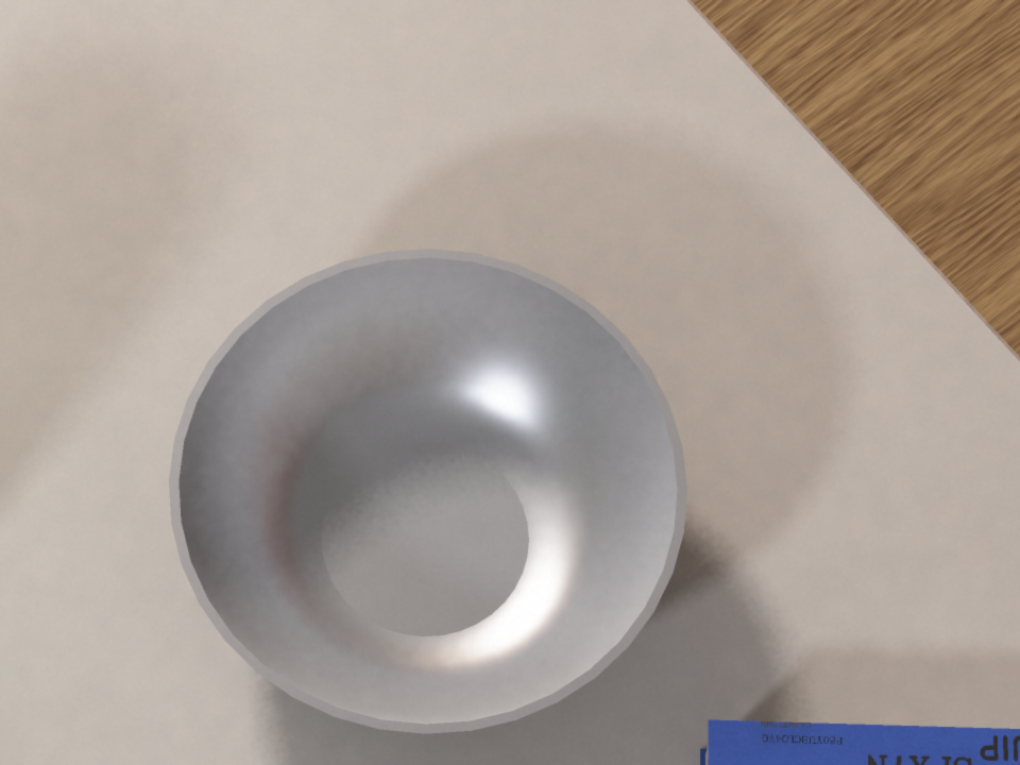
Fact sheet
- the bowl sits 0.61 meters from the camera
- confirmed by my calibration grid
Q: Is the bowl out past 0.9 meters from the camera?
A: no
